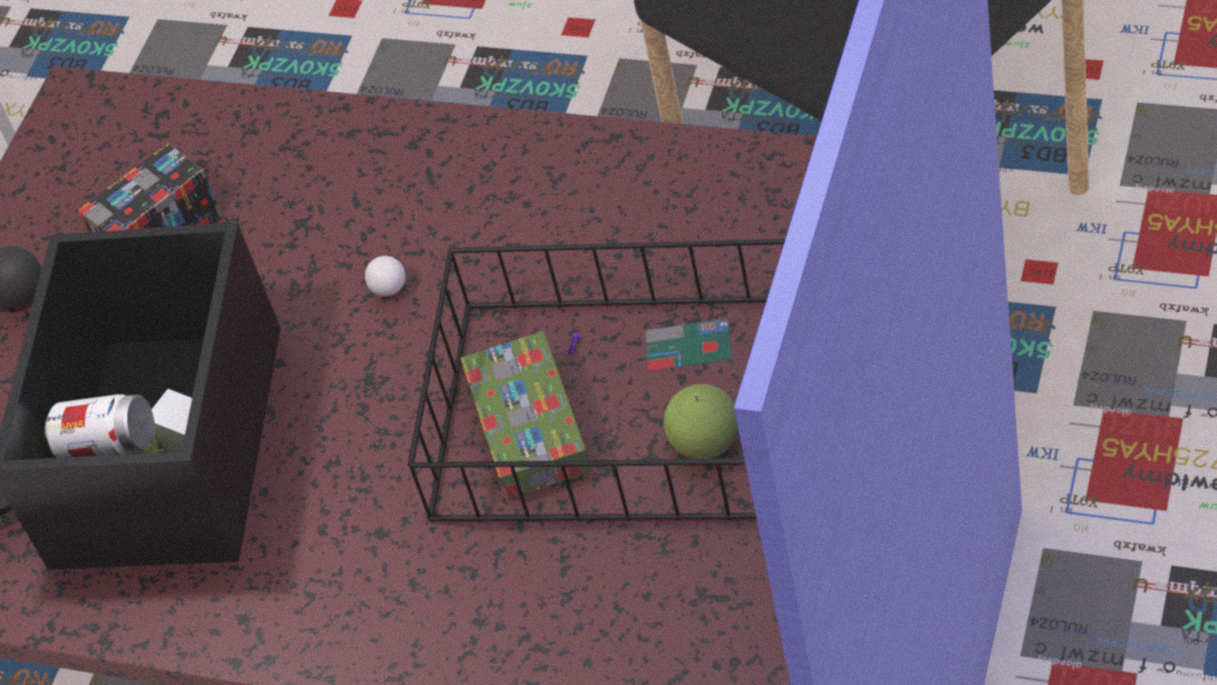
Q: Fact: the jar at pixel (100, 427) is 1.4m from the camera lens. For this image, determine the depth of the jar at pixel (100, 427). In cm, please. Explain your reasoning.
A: Depth: about 140.0 cm (from the question)
Answer: 140.0 cm
